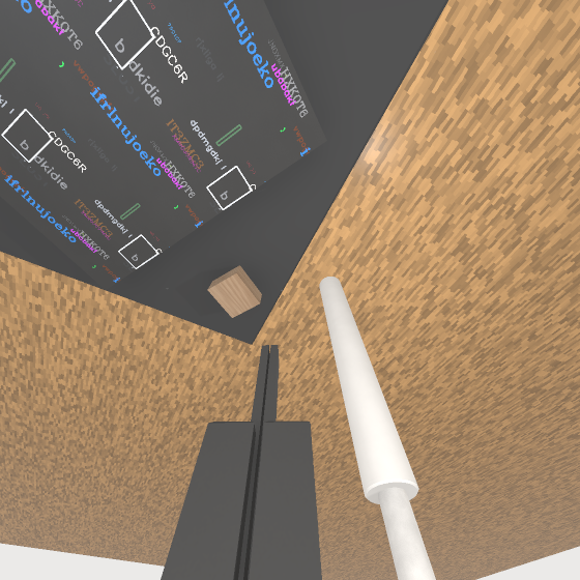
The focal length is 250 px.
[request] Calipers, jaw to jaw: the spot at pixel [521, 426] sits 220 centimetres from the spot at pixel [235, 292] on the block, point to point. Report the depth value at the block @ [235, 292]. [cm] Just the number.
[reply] 22.3
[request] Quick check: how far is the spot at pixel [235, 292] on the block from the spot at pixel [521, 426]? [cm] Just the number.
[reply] 220
